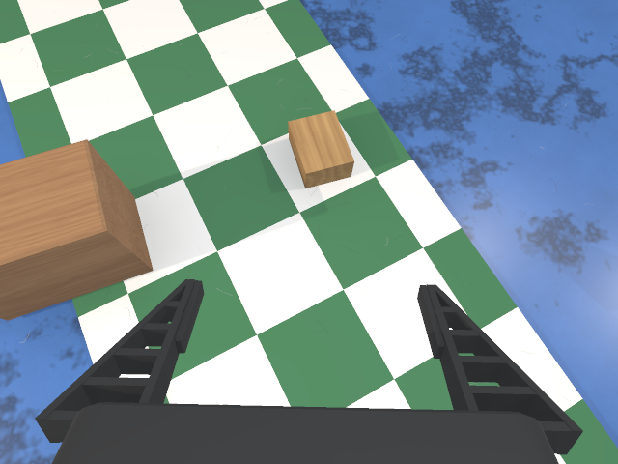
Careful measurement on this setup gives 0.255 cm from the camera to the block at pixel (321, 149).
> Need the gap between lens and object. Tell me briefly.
It looks closer to 0.255 m, so I'd double-check that 0.255 cm.
